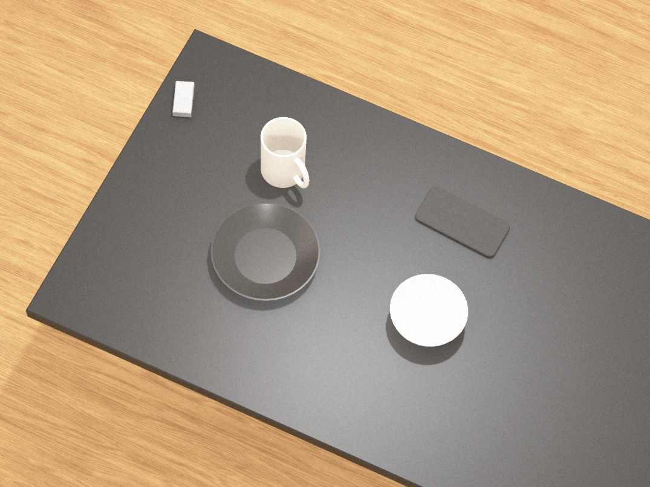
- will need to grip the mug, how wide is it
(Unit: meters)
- 0.08 m.
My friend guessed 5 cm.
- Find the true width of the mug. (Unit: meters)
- 0.08 m.
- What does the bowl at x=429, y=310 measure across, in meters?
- 0.13 m.
